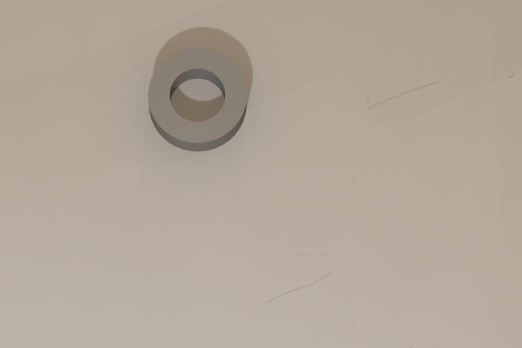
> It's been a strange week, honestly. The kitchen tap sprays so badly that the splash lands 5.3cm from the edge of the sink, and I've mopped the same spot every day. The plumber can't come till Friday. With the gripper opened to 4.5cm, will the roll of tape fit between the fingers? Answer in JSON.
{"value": false}
